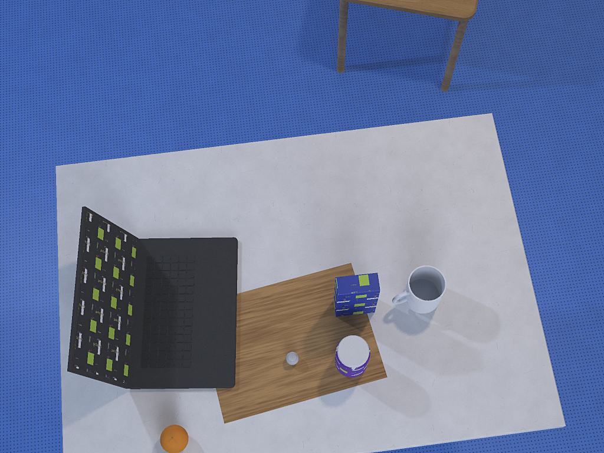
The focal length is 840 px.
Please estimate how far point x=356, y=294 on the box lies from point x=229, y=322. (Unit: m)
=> around 0.32 m
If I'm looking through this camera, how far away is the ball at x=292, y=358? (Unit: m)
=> around 1.86 m
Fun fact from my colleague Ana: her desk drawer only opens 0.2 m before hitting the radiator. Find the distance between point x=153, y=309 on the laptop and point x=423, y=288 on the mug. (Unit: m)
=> around 0.62 m
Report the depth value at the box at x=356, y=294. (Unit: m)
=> around 1.77 m
